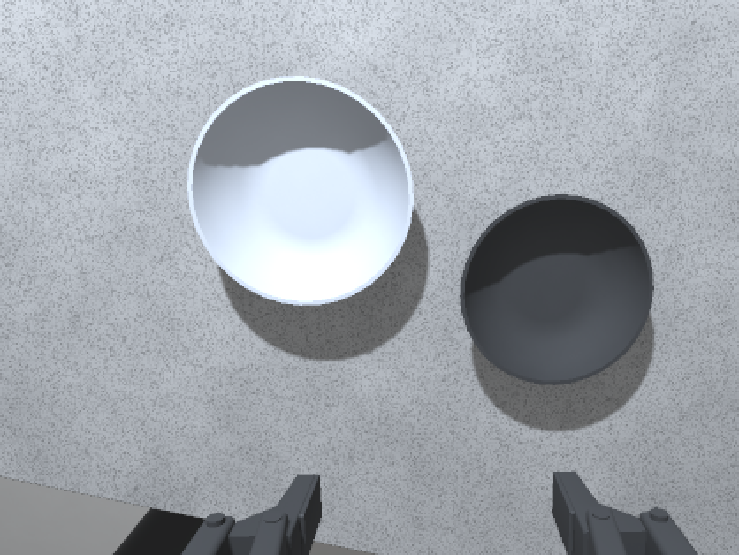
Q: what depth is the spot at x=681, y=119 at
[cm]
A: Roughly 39.8 cm from the viewpoint.
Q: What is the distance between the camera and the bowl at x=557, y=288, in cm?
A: That's 42.3 cm.
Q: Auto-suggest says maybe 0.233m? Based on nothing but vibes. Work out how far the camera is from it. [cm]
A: The bowl at x=557, y=288 sits about 42.3 cm away.
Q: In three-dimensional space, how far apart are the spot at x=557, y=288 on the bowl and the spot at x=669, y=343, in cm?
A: Close to 10.2 cm.
